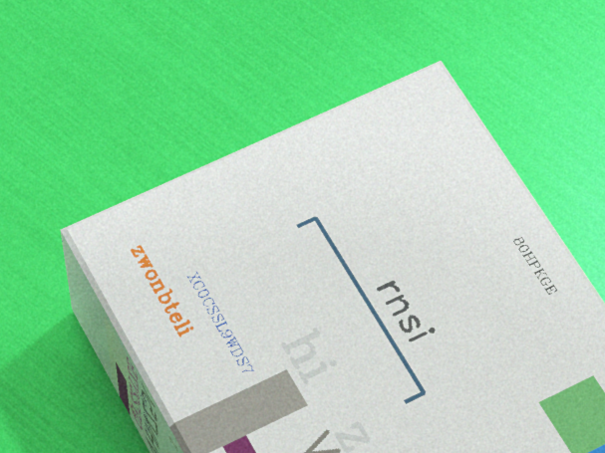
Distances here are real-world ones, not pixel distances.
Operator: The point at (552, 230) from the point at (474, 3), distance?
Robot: That's roughly 6.5 centimetres.
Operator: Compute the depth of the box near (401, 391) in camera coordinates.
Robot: Approximately 31.6 centimetres.
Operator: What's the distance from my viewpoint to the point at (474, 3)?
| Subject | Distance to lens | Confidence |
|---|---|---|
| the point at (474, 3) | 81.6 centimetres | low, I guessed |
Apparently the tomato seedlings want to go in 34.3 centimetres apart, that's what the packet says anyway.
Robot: The point at (474, 3) sits about 38.2 centimetres away.
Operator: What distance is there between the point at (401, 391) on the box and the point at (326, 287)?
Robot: About 1.9 centimetres, straight-line.
